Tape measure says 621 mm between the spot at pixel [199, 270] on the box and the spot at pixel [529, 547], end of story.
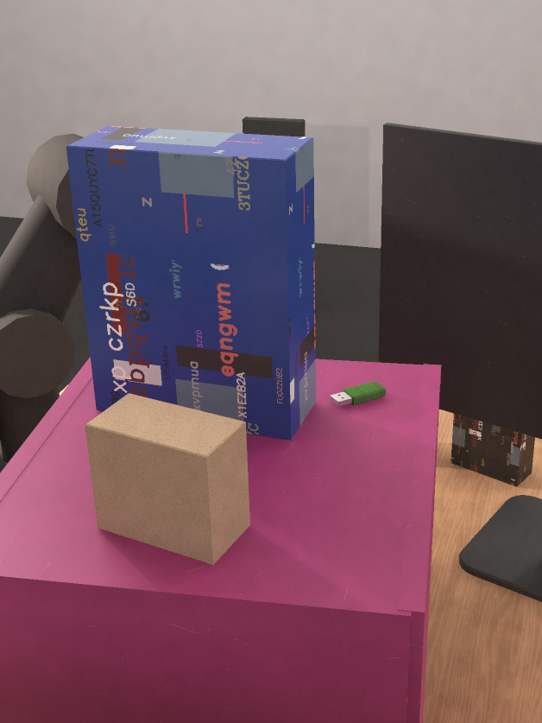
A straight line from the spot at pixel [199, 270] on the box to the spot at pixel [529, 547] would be 621 mm long.
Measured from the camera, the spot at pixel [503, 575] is 1093 mm away.
